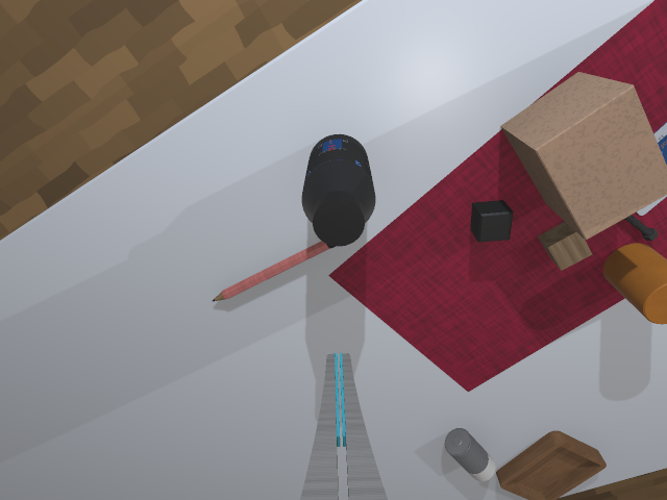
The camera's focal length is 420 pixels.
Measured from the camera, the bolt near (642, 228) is 13.7 inches away.
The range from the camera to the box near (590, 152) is 10.2 inches.
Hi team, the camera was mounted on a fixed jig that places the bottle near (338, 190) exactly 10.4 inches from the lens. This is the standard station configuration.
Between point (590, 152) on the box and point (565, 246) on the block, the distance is 4.6 inches.
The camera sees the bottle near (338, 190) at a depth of 10.4 inches.
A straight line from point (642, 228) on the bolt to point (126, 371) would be 22 inches long.
